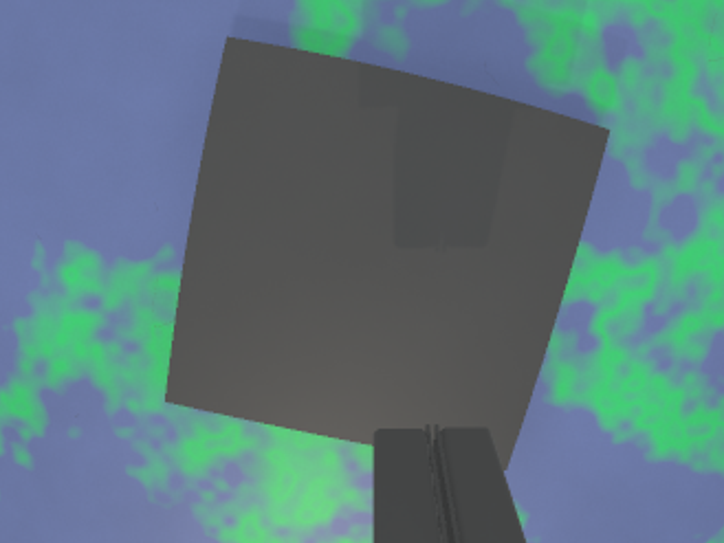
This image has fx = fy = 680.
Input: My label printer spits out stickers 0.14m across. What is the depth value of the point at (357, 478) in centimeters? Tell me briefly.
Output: The range from the camera to the point at (357, 478) is 19.5cm.
